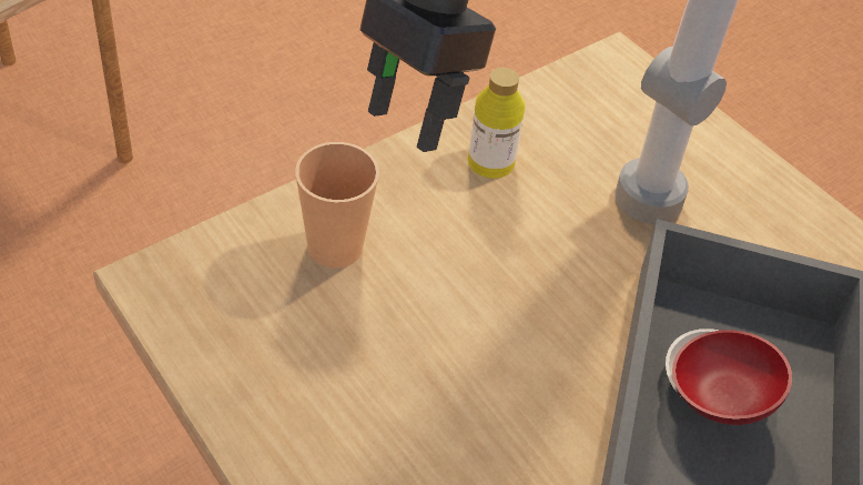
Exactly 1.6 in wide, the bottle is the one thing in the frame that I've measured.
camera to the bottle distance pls 37 in
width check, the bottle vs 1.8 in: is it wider no
